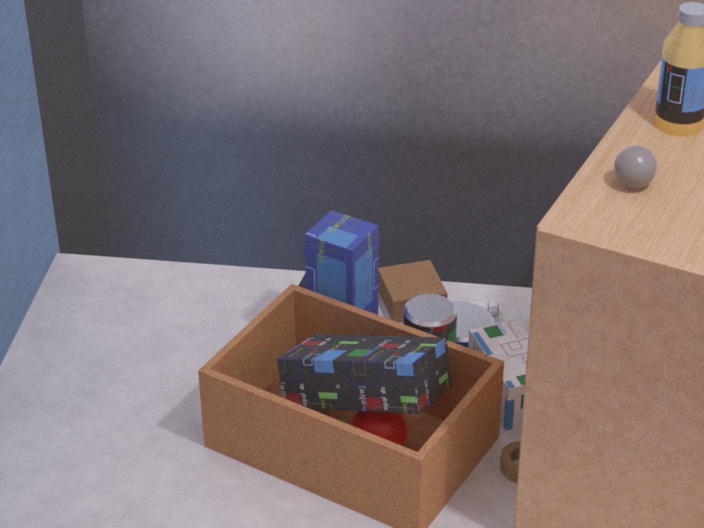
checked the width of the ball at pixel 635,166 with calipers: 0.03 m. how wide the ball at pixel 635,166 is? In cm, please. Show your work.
Actual size ≈ 3.0 cm (as stated)
No estimate is needed, so the answer is 3.0 cm.
